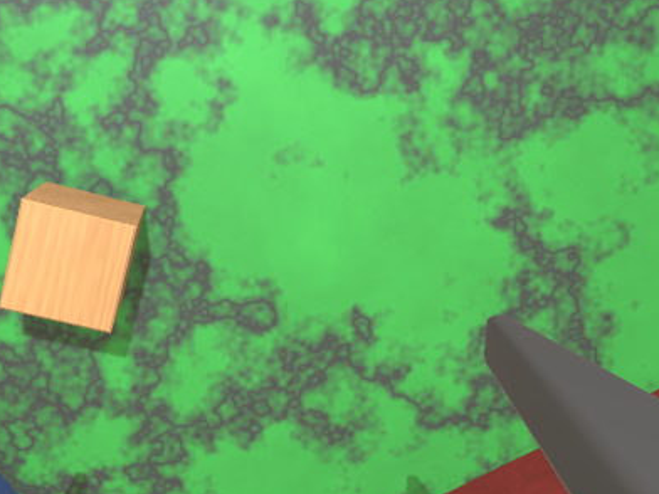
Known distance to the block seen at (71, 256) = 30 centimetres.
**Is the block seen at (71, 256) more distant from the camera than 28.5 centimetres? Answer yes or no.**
Yes

